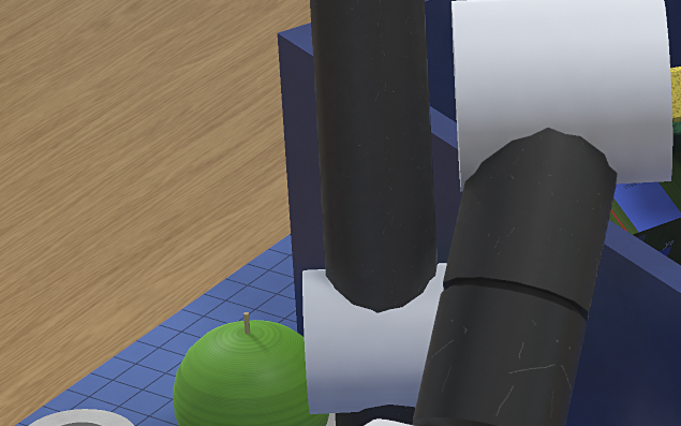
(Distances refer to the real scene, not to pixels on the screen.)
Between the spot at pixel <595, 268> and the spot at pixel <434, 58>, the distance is 2.2ft.
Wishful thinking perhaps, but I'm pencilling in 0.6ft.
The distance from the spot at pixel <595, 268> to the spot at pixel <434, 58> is 2.2ft.
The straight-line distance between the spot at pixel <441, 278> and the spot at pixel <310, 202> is 0.8ft.
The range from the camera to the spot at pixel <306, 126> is 6.2ft.
